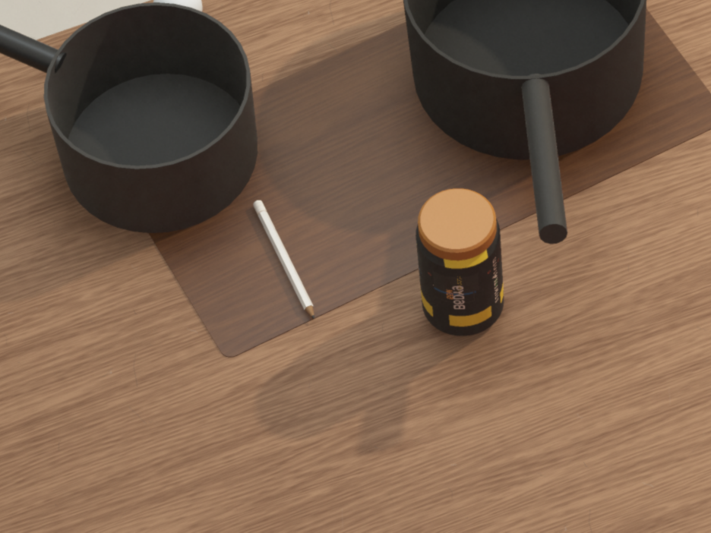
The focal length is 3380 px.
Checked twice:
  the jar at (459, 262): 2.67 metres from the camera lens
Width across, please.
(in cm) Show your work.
Distance = 267.0 cm (from the question)
Endpoints: (419, 266), (501, 258)
Apparent size = sqrt((501 - 419)^2 + (266 - 258)^2) = 82 px
Physical size = distance * apparent size / focal length = 267.0 * 82 / 3380 = 6.5 cm
